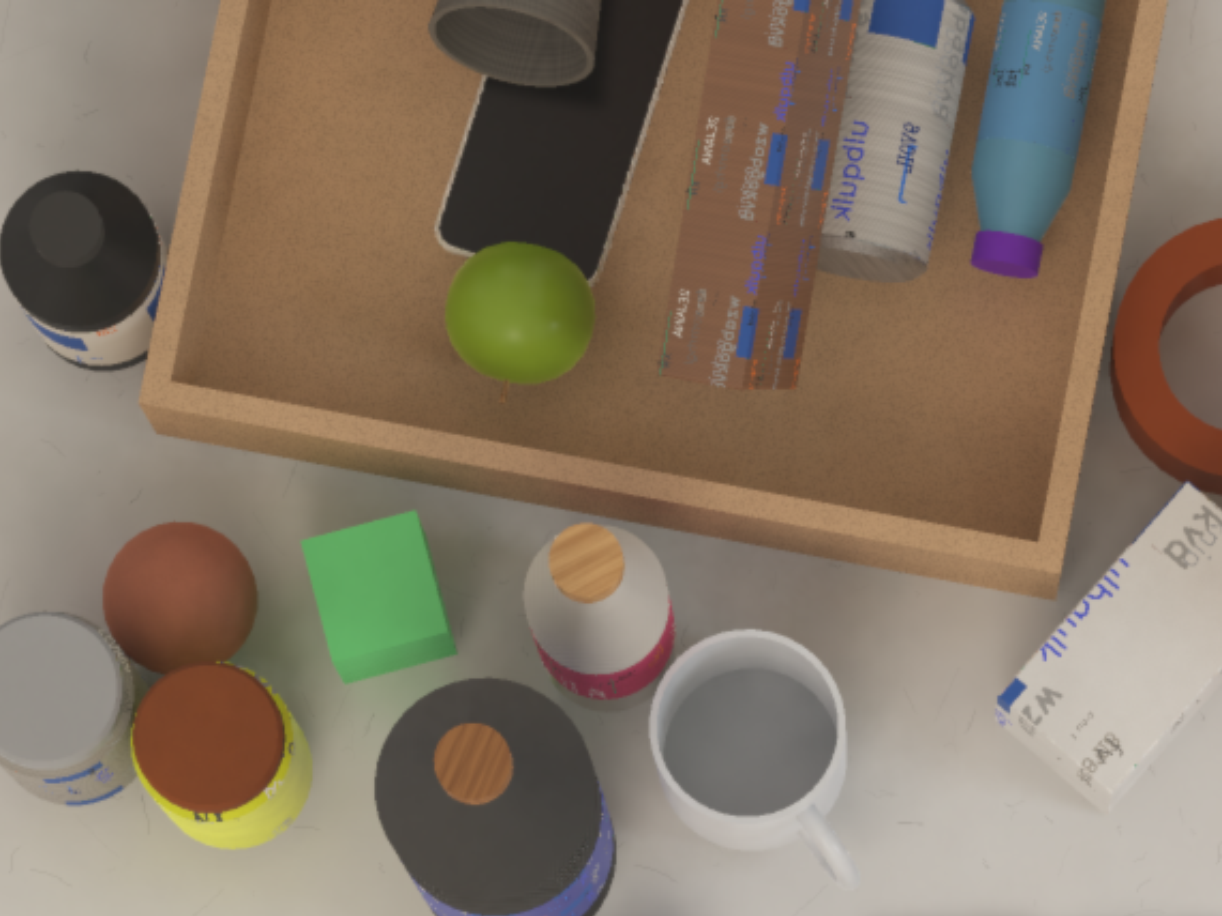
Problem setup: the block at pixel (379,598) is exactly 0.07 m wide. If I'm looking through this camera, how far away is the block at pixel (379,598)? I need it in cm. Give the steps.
Physical size ≈ 7.0 cm, as given
Edges: (319, 613), (437, 582)
Apparent size = √((437 − 319)² + (613 − 582)²) = 122 px
Focal length ≈ 6780 px
Depth = focal length × physical size ÷ apparent size = 6780 × 7.0 ÷ 122 = 389.0 cm
